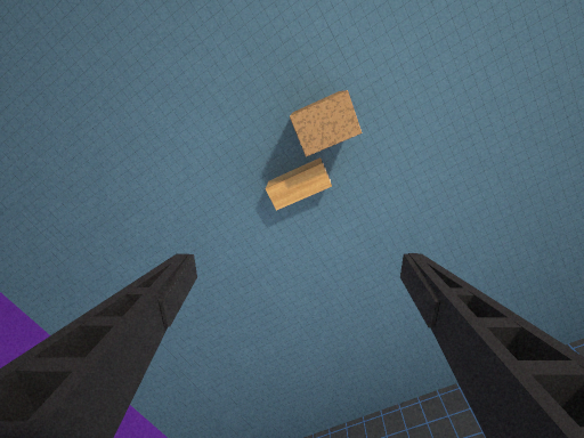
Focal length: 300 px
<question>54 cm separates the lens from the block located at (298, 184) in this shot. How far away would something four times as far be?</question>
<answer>216 cm</answer>
